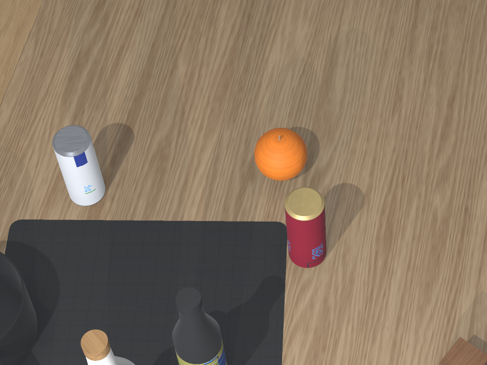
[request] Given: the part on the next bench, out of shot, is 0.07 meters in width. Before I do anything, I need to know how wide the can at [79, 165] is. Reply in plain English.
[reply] The can at [79, 165] measures 0.05 meters across.
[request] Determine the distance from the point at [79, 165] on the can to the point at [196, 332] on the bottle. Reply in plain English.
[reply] The vector from the point at [79, 165] on the can to the point at [196, 332] on the bottle has a length of 0.35 meters.
